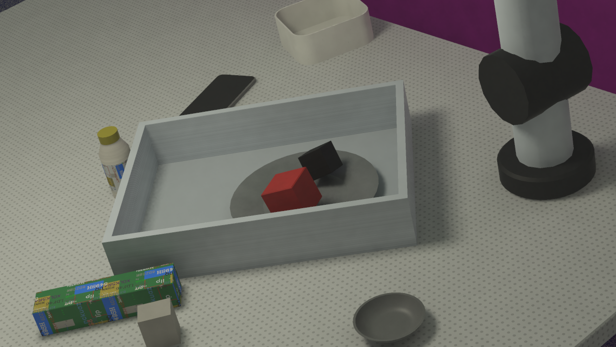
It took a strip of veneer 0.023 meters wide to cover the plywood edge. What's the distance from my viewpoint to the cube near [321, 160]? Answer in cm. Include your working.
True size ≈ 4.7 cm
Edge pixels: (307, 168), (337, 153)
Apparent size = √((337 - 307)² + (168 - 153)²) = 34 px
Focal length ≈ 1220 px
Depth = focal length · true size / apparent size = 1220 · 4.7 / 34 = 168.6 cm
